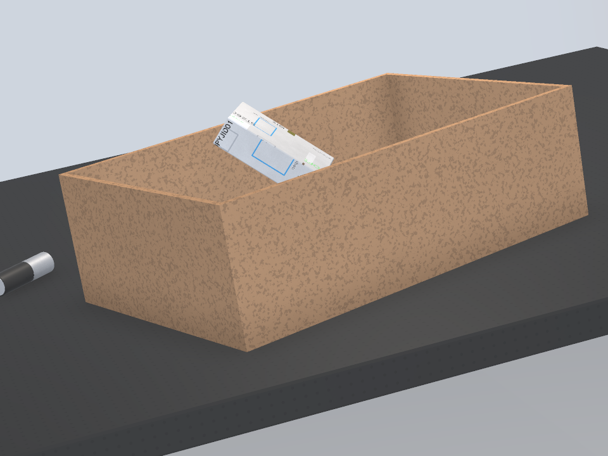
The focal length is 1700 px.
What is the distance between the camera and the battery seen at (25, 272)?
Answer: roughly 1.61 m
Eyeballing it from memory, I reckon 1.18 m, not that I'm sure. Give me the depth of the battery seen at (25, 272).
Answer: roughly 1.61 m
